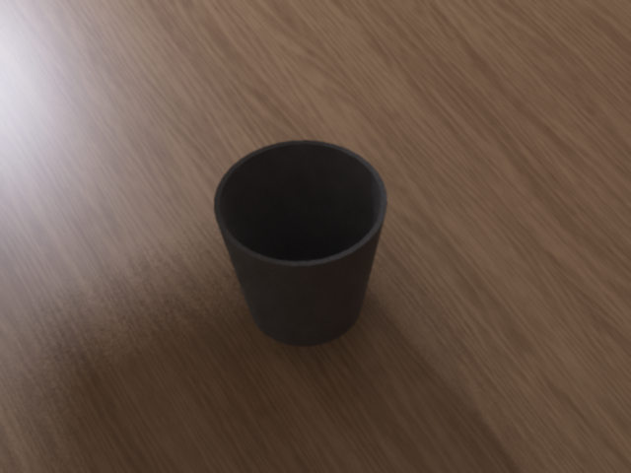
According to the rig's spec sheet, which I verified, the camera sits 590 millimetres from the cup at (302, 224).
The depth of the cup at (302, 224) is 590 millimetres.
